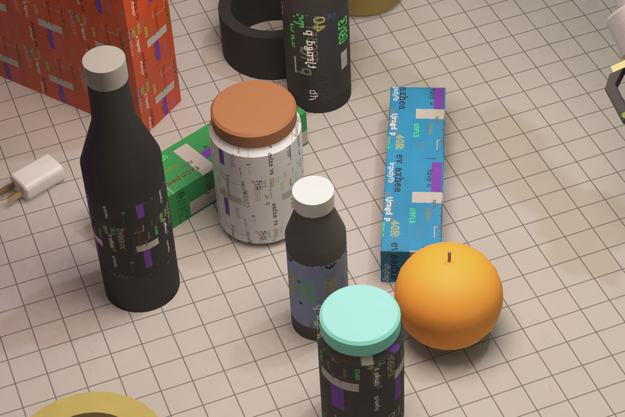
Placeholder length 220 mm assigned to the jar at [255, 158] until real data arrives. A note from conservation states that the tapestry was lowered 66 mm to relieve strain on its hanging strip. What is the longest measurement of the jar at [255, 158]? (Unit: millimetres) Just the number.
132

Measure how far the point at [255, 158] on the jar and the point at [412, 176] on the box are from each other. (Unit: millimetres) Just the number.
144

